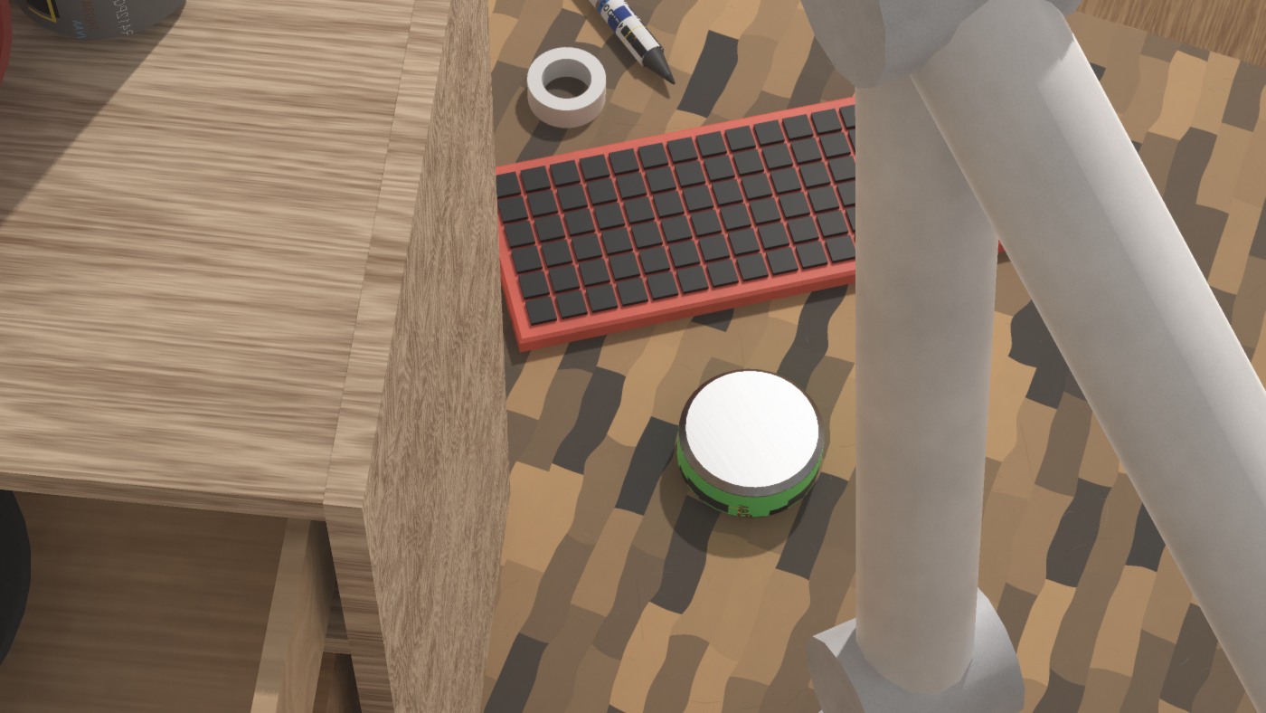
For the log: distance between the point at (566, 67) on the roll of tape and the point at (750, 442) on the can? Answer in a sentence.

In the real scene, the point at (566, 67) on the roll of tape and the point at (750, 442) on the can are separated by 0.3 m, point to point.

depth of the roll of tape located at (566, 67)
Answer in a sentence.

Seen from the camera, the roll of tape located at (566, 67) lies at a depth of 1.6 m.

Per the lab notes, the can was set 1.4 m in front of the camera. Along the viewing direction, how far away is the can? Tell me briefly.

The camera is separated from the can by 1.4 m.

